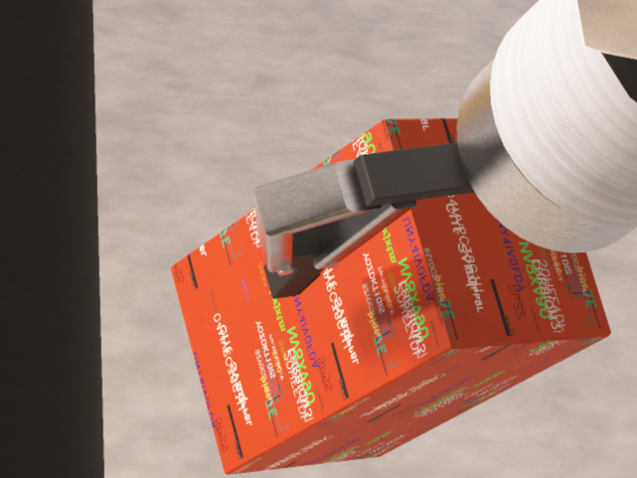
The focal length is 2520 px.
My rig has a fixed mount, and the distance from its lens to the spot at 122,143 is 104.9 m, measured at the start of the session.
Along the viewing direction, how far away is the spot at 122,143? About 104.9 inches, going by the photo. Is 104.9 m a typo?
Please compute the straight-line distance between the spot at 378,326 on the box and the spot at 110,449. I get 53.6 inches.
